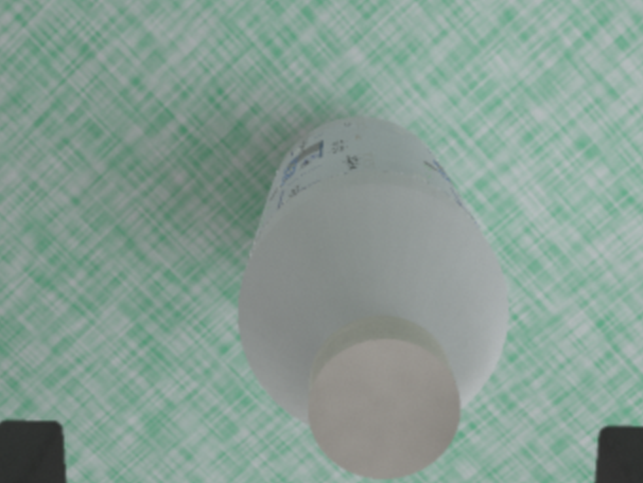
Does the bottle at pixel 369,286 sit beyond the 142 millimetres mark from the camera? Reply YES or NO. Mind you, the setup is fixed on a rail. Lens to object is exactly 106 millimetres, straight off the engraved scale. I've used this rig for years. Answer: NO
